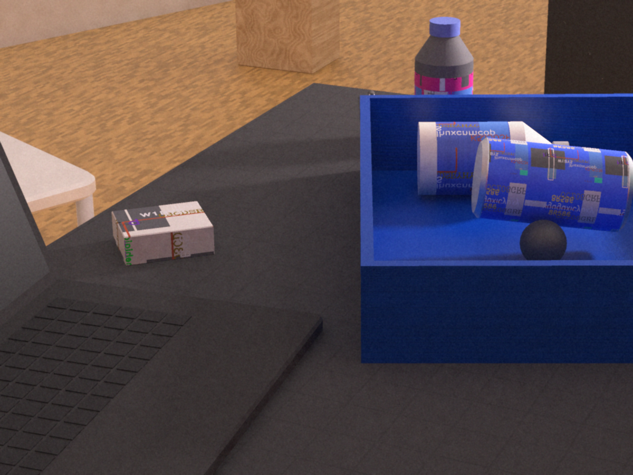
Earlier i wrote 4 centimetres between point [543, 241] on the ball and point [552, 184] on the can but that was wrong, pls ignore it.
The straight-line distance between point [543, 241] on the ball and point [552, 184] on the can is 5 centimetres.
